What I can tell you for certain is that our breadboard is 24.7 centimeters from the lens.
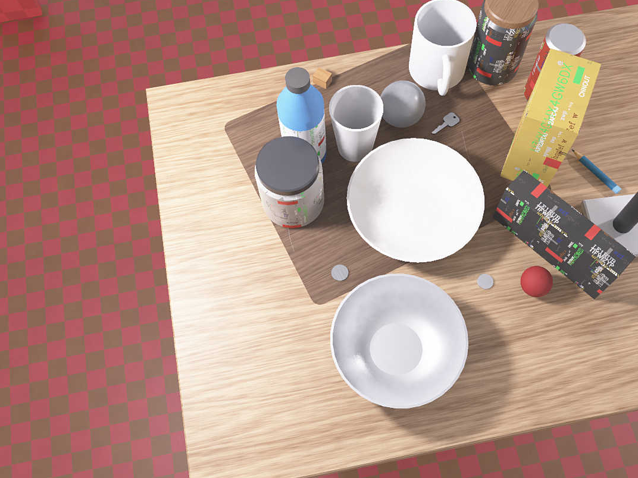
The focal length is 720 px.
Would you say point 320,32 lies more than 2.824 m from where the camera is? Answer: No.
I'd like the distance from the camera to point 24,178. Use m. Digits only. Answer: 1.895
